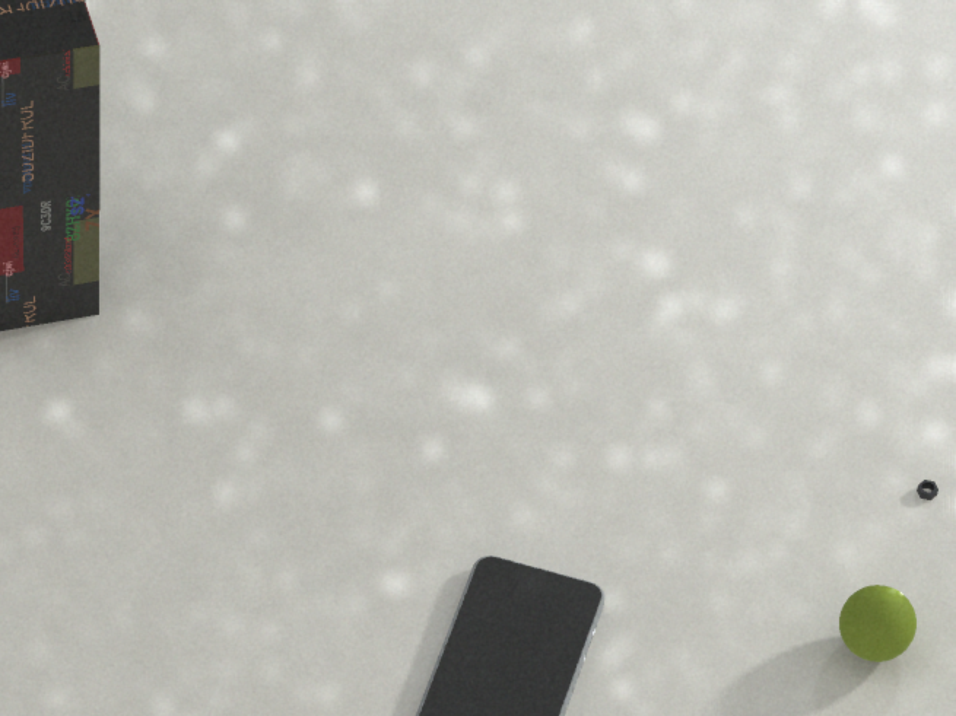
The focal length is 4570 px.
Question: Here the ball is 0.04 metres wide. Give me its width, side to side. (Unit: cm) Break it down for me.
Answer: Actual size ≈ 4.0 cm (as stated)
There's nothing to calculate: the width is 4.0 cm.
